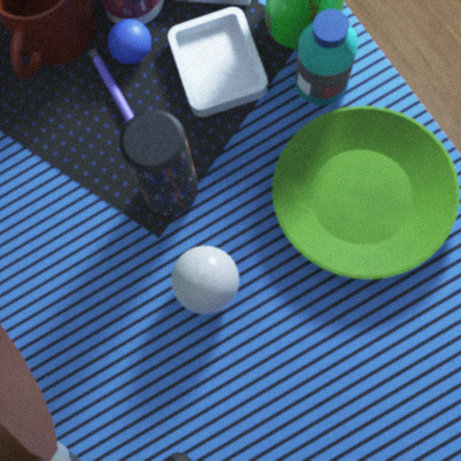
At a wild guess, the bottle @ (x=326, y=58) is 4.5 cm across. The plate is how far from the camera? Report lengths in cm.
67.8 cm.
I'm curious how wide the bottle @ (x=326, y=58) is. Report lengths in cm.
Roughly 4.9 cm.
